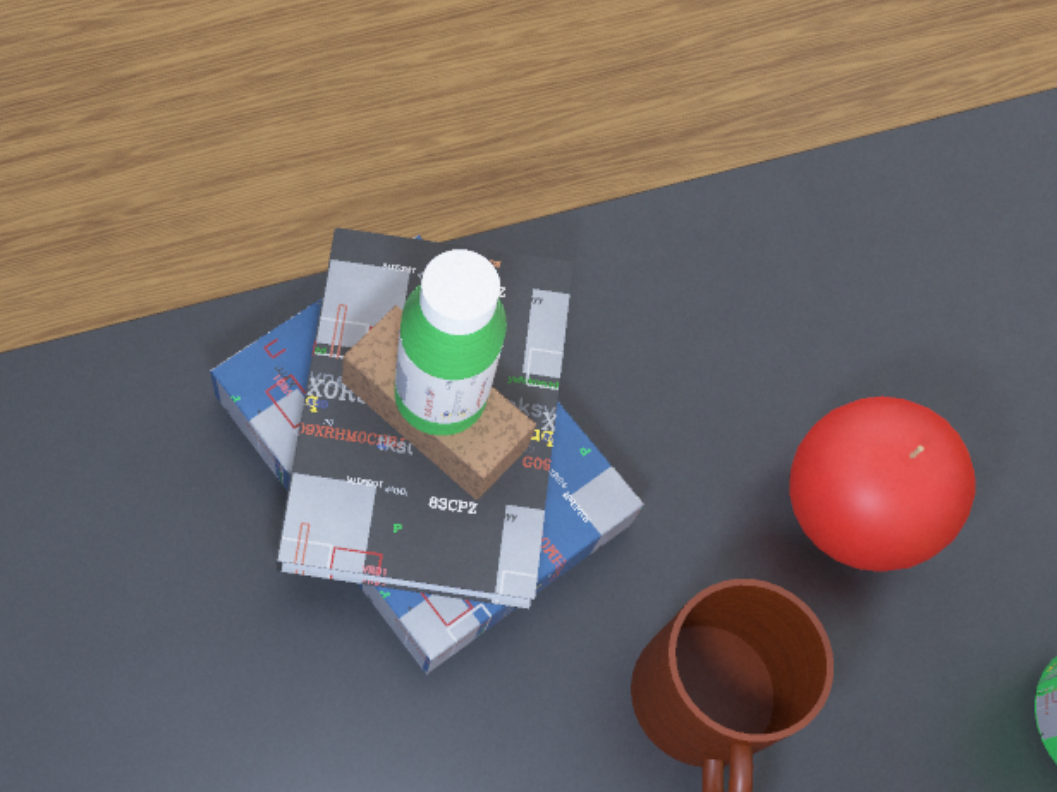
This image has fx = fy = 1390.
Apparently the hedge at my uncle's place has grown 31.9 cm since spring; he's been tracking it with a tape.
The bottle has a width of 4 cm.
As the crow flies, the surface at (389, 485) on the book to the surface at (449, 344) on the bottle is 12 cm.
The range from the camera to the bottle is 54.7 cm.
